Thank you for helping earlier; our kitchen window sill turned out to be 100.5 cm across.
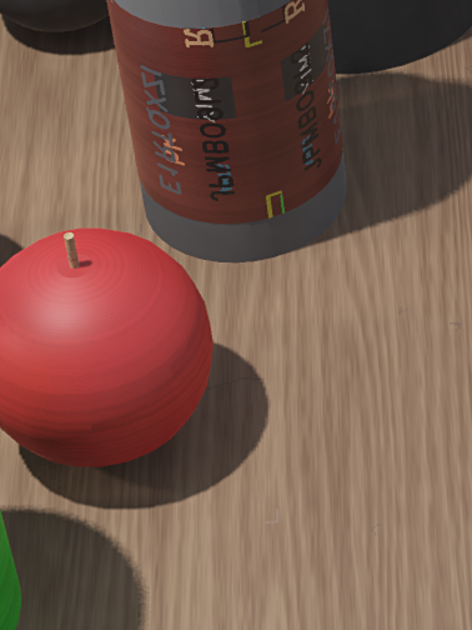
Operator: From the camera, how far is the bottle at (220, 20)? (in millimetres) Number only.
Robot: 670
